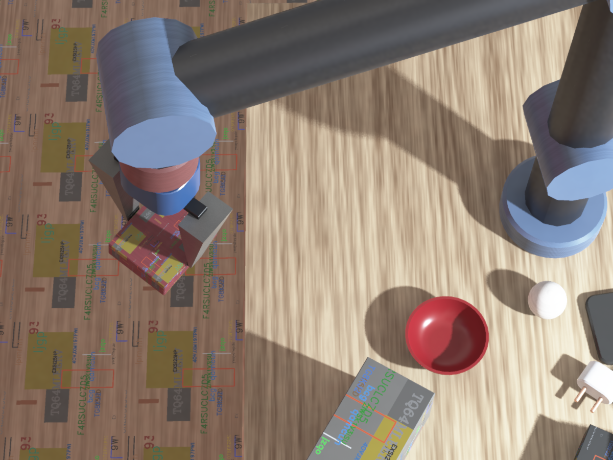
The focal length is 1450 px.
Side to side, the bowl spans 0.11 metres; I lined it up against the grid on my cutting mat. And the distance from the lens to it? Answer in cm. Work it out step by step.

Physical size ≈ 11.0 cm (given)
Edge pixels: (405, 335), (488, 335)
Size in pixels = 488 - 405 = 83 px
Distance = focal length * physical size / size in pixels = 1450 * 11.0 / 83 = 192.2 cm
